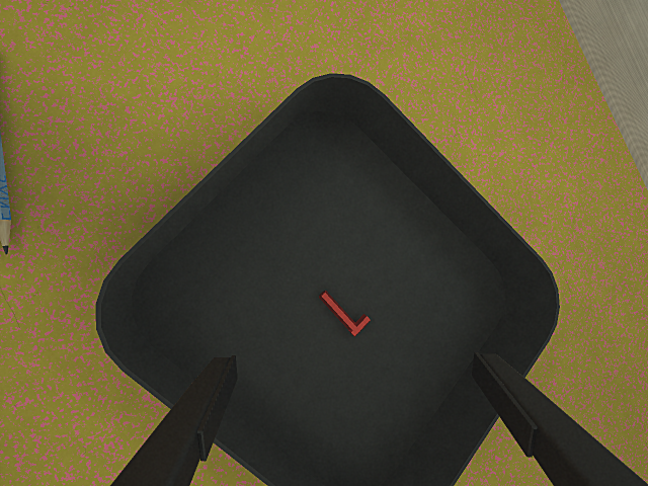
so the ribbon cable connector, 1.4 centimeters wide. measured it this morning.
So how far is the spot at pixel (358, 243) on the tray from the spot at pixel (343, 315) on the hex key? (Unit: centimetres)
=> 5.1
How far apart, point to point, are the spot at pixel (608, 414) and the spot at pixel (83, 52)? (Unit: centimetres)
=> 47.2
